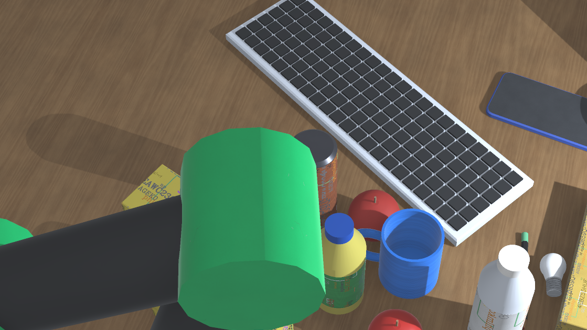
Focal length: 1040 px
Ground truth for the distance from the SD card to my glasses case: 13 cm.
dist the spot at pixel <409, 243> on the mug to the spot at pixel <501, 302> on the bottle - 18 cm
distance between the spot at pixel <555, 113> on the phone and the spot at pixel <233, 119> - 41 cm
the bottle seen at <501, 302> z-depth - 103 cm
